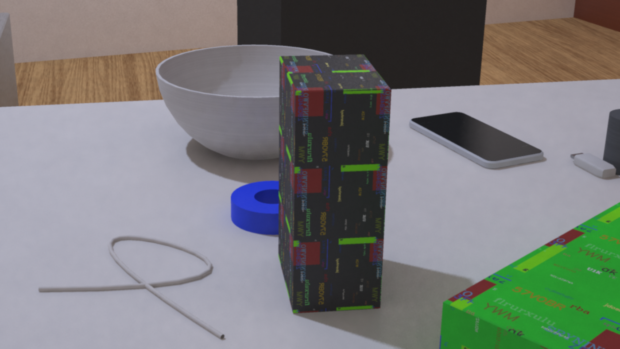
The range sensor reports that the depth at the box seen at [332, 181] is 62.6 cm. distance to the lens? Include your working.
Depth ~ 62.6 cm (as stated)
There's nothing to calculate: the depth is 62.6 cm.
